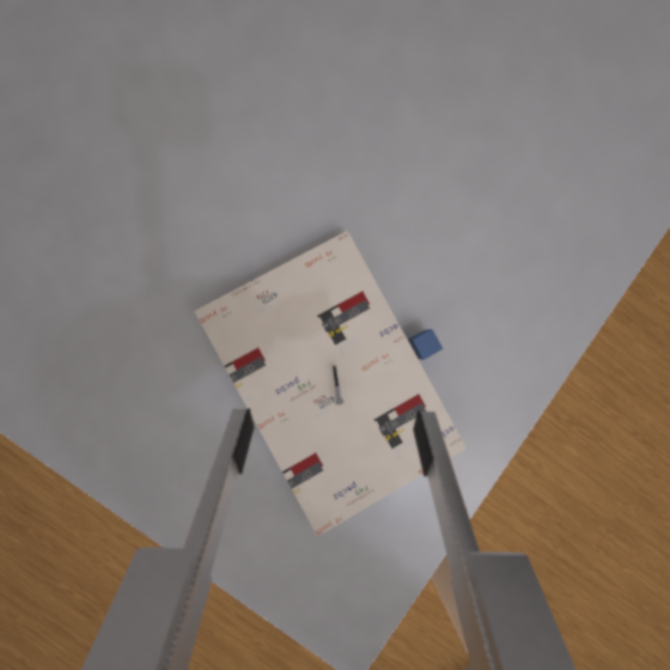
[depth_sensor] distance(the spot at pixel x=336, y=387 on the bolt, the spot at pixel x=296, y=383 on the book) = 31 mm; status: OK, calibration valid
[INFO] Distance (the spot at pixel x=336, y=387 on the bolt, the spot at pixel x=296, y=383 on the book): 31 mm
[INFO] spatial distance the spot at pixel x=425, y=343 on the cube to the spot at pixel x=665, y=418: 1414 mm
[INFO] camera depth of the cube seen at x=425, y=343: 235 mm
